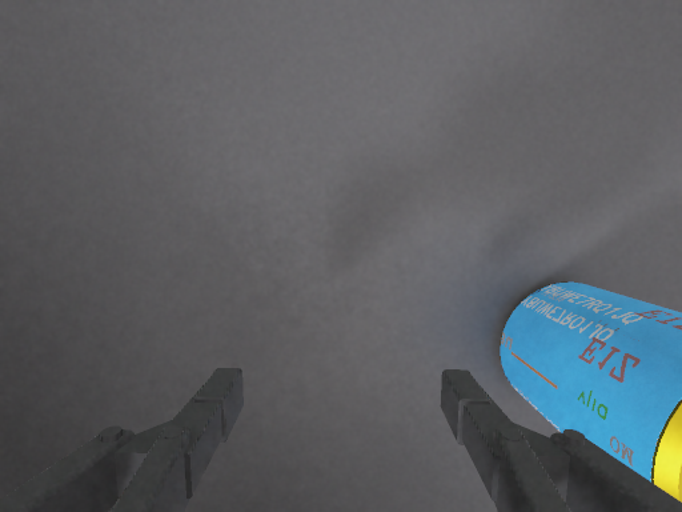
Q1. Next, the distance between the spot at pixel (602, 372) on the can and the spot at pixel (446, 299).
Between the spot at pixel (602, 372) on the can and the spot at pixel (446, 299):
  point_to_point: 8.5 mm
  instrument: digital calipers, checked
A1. That 8.5 mm doesn't fit this picture. I'd estimate 8.5 centimeters.

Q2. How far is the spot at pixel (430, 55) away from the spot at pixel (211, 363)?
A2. 20.3 centimeters

